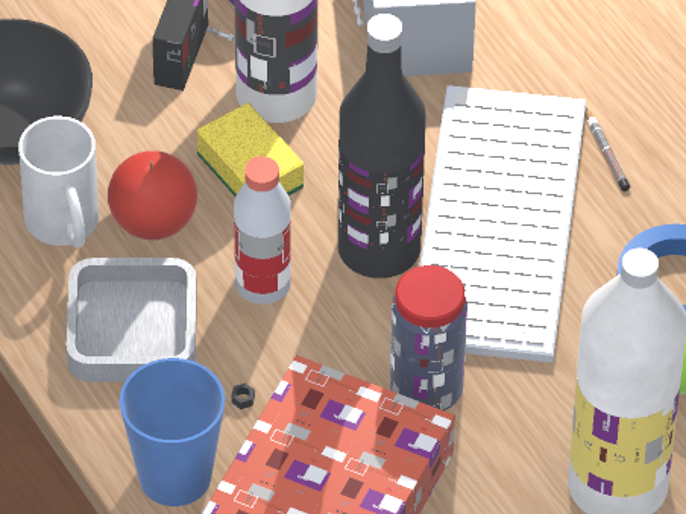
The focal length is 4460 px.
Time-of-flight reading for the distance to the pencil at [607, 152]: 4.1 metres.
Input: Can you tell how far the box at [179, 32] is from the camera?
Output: Roughly 4.11 metres
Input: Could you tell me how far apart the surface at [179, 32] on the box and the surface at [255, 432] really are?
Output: Roughly 0.46 metres
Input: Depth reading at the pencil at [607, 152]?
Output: 4.1 metres
